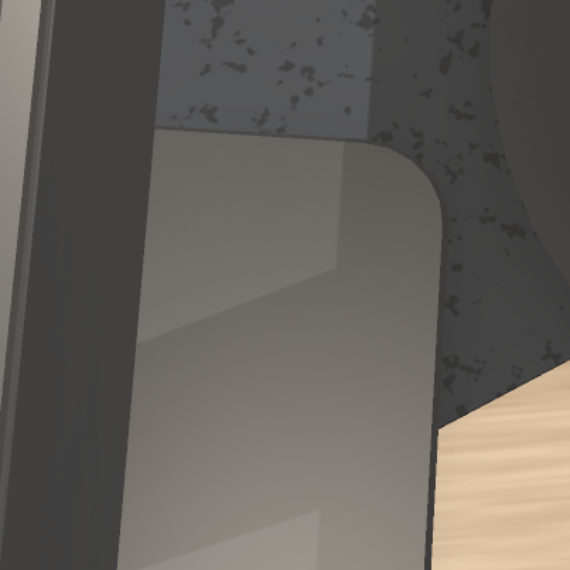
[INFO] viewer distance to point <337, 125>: 108 centimeters
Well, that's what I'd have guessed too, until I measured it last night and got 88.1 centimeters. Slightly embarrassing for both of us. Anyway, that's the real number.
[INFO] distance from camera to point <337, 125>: 88.1 centimeters
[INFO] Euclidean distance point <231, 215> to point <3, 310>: 40.7 centimeters
